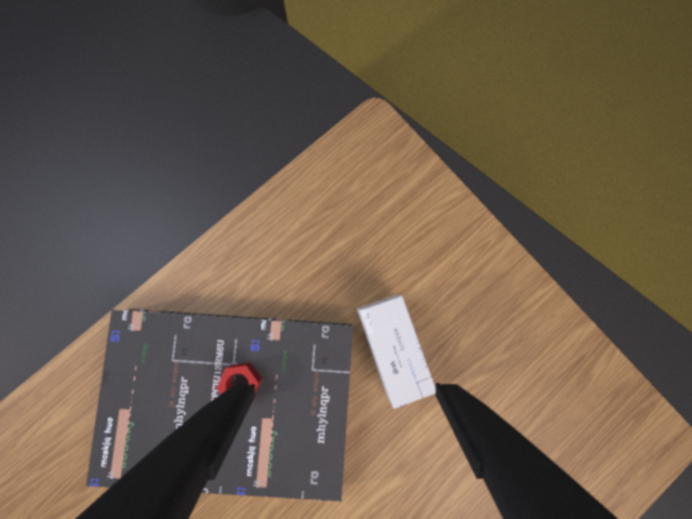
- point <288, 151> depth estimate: 28.9 centimeters
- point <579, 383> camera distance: 27.3 centimeters
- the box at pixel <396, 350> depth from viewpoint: 23.4 centimeters
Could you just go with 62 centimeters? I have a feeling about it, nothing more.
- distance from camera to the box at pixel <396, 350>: 23.4 centimeters
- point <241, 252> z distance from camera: 27.7 centimeters
